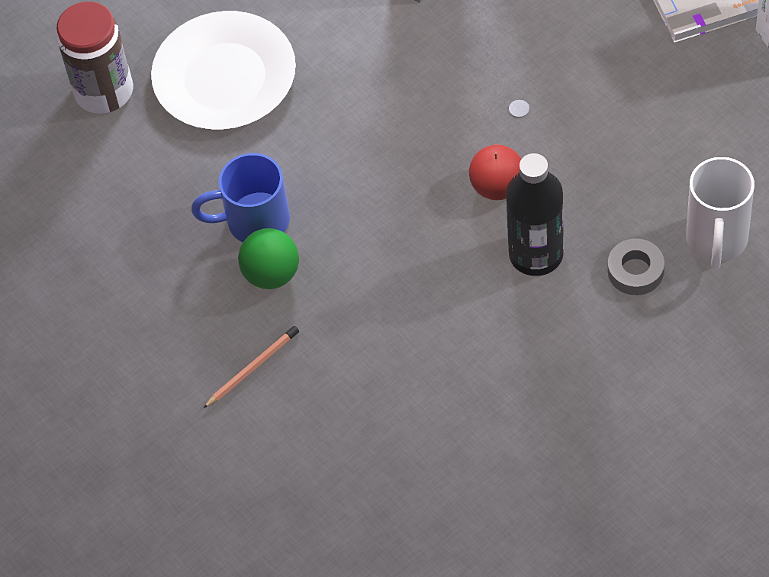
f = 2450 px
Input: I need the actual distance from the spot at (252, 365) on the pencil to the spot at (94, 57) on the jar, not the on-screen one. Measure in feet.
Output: 1.3ft.
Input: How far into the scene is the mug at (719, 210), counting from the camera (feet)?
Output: 8.7ft.
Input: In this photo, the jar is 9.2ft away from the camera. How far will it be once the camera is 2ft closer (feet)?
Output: 7.2ft.
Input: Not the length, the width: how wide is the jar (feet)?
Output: 0.2ft.
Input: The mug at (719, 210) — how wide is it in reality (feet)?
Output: 0.2ft.
